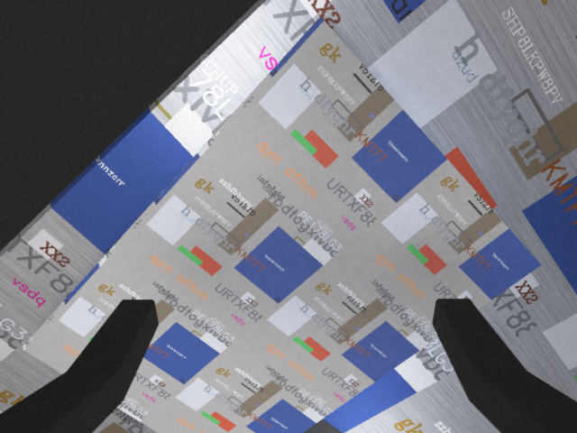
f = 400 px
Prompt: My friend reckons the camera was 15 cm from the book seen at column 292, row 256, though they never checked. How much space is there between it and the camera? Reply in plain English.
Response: It's roughly 16.4 cm from the lens.

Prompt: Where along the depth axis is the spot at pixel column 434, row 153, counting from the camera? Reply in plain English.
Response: Looks like 14.7 cm.

